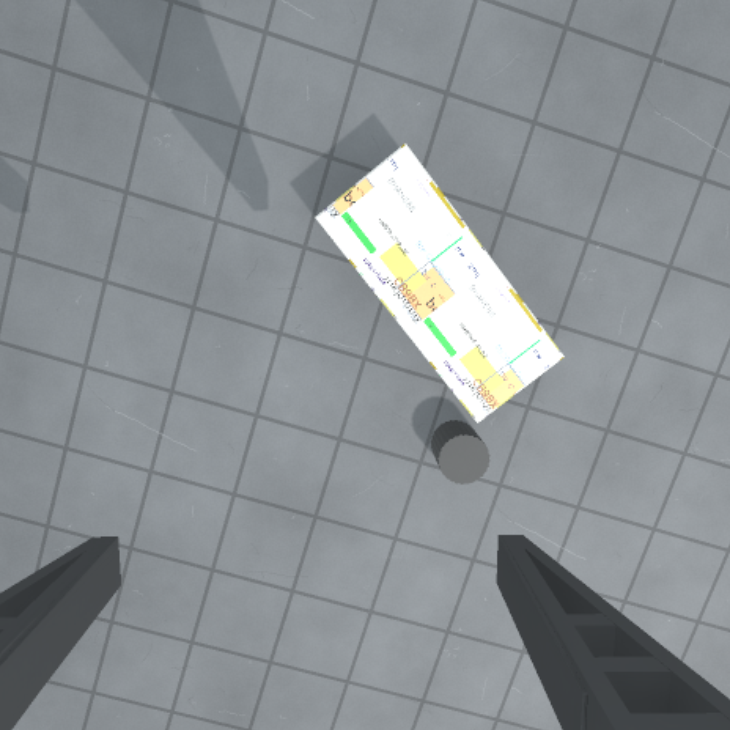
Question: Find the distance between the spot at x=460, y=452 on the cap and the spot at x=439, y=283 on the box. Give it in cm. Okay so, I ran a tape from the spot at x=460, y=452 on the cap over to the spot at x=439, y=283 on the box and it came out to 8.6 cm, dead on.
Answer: 8.6 cm.

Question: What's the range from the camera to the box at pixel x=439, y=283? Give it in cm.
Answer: Around 27.1 cm.

